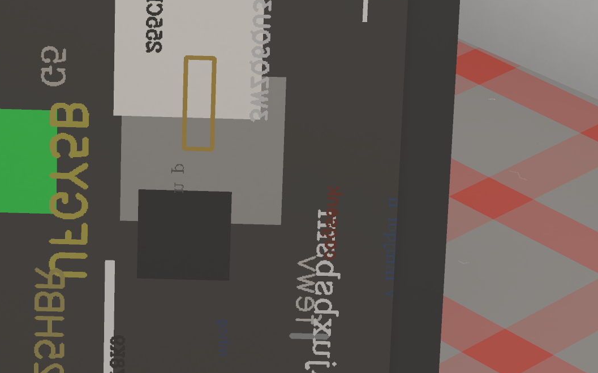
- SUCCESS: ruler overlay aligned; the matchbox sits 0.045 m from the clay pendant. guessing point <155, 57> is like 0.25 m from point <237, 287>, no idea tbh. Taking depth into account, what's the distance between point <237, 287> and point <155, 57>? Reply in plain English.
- I'd say 0.045 m.
